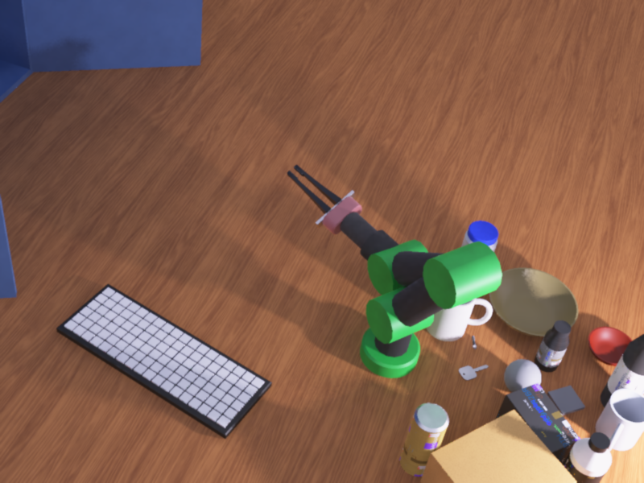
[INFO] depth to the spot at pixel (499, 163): 2.08 m
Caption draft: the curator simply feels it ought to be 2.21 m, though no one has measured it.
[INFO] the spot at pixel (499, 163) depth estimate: 2.08 m
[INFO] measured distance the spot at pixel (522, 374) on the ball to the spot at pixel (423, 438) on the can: 0.27 m
